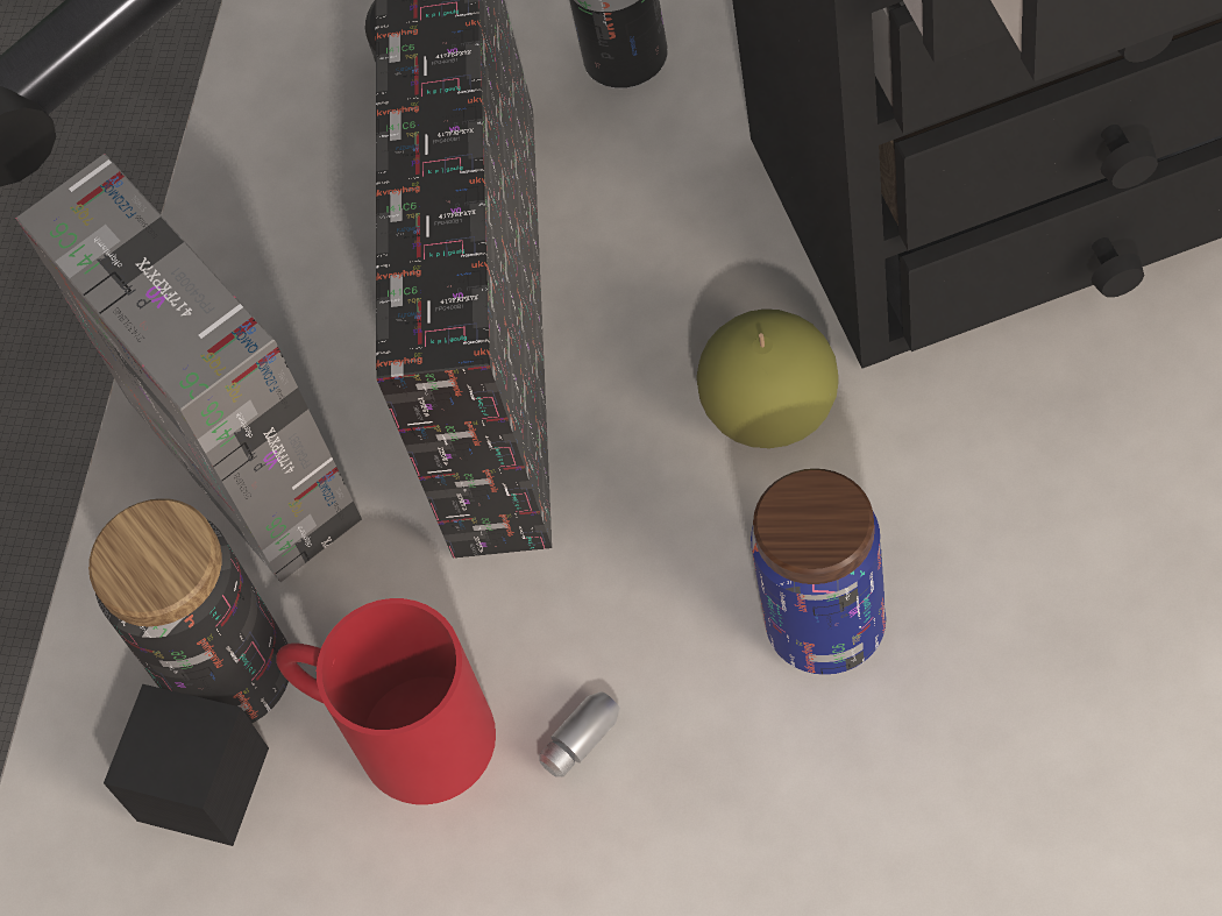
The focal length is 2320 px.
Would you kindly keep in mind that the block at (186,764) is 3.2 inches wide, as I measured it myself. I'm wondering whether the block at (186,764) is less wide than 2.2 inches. No
